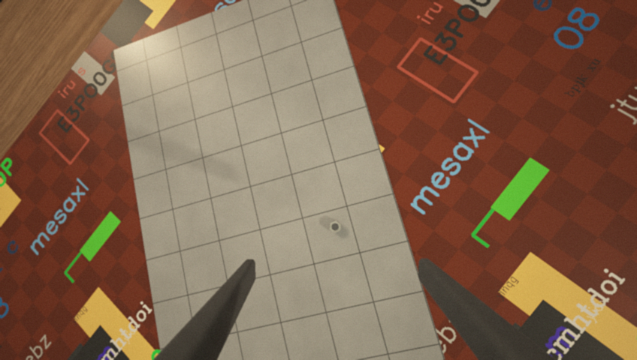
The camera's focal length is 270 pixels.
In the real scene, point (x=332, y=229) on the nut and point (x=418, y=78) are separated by 16.1 cm, point to point.
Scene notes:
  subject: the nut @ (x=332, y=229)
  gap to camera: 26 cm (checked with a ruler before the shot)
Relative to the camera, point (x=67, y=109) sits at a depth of 33.6 cm.
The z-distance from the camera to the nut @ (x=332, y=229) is 26 cm.
